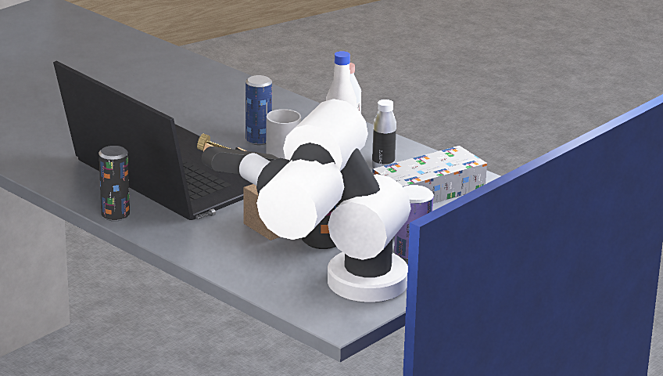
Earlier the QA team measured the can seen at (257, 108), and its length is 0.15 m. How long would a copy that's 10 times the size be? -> 1.5 m
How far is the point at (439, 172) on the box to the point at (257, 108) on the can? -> 0.45 m
